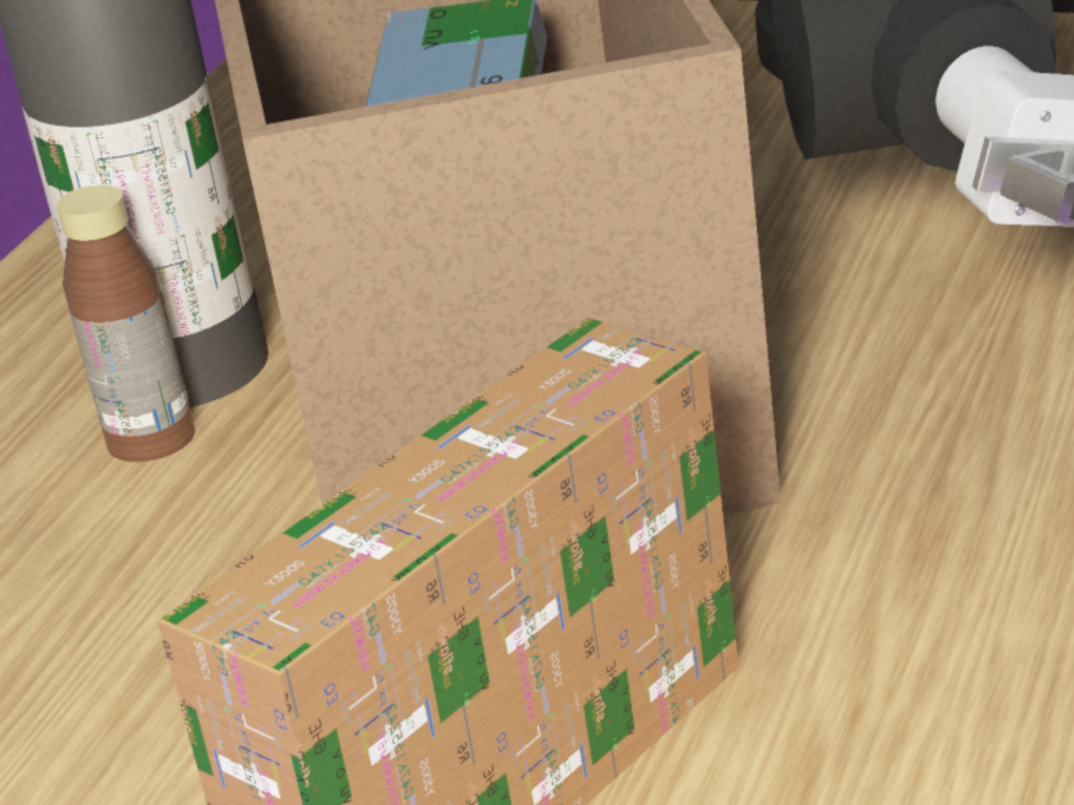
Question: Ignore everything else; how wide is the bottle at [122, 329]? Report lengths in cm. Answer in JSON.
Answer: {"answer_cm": 4.2}

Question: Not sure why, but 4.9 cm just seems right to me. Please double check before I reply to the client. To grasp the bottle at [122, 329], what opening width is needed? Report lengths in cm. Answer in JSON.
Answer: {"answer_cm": 4.2}

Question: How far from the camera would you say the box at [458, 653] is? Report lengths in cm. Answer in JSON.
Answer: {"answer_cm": 84.6}

